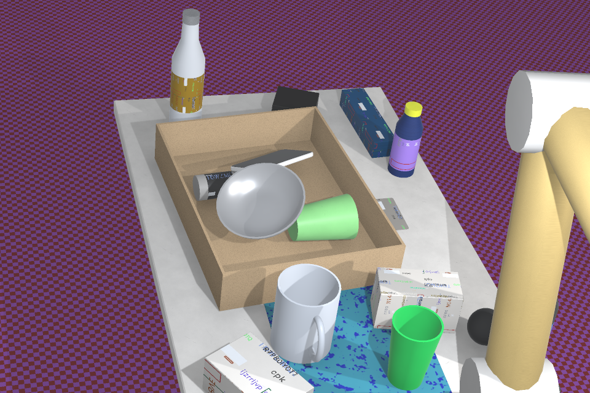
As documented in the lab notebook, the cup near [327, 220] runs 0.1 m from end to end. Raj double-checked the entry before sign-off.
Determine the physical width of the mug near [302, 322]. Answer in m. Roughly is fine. 0.1
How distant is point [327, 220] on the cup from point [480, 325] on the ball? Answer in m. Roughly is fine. 0.3
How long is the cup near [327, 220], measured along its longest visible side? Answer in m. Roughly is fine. 0.1
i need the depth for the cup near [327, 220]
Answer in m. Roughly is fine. 1.8
